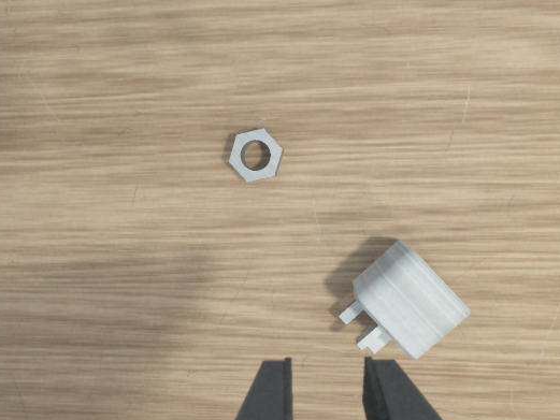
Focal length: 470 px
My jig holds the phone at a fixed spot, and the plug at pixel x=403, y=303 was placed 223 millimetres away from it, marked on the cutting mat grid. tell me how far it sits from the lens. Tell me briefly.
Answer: It's 223 millimetres away.
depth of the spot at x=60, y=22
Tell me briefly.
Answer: It's 272 millimetres away.
